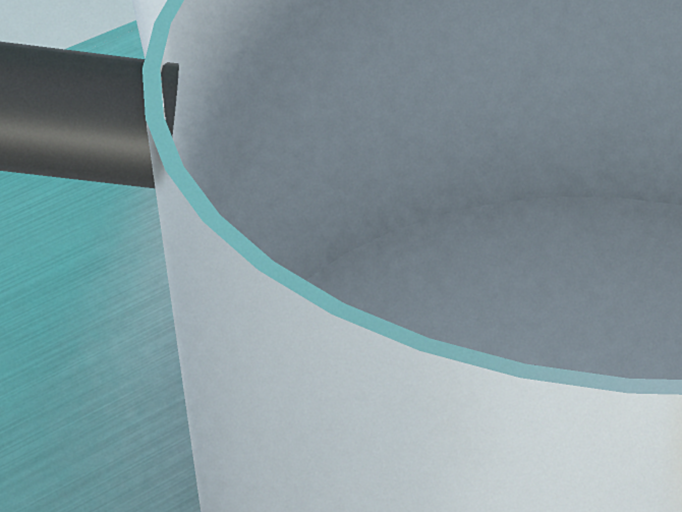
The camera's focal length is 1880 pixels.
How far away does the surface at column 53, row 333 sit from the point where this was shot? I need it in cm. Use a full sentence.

The surface at column 53, row 333 is at a depth of 41.1 cm.

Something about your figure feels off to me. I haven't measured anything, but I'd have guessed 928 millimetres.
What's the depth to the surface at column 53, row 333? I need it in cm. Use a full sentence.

Seen from the camera, the surface at column 53, row 333 lies at a depth of 41.1 cm.

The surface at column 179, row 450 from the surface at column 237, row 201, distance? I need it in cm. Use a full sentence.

The distance from the surface at column 179, row 450 to the surface at column 237, row 201 is 5.2 cm.

